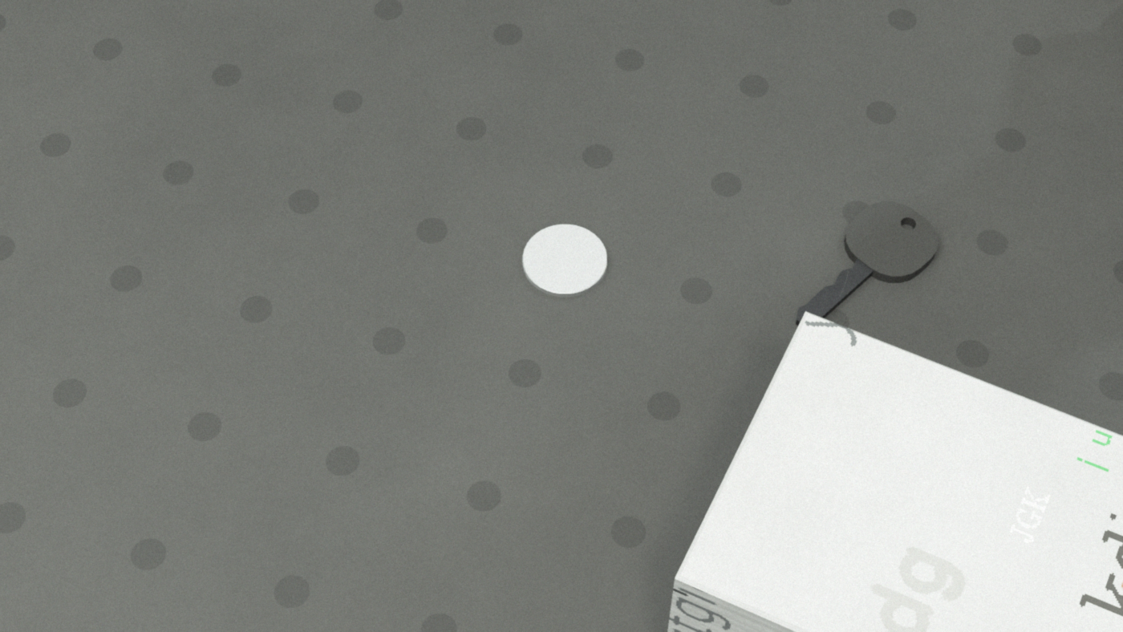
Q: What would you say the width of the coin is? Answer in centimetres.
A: I'd say 2 centimeters.
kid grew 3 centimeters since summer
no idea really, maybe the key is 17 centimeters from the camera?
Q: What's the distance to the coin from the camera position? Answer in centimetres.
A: About 46 centimeters.
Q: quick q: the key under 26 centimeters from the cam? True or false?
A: false
